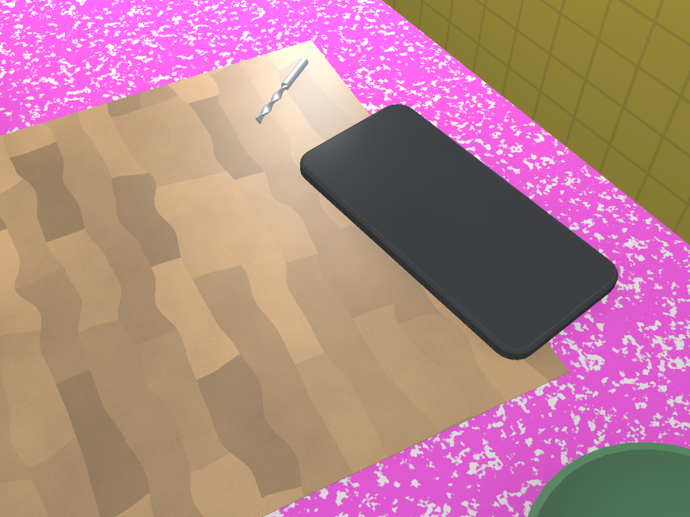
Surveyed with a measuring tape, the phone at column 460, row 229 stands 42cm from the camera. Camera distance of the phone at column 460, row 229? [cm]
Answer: 42cm
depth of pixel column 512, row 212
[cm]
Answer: 42.8cm
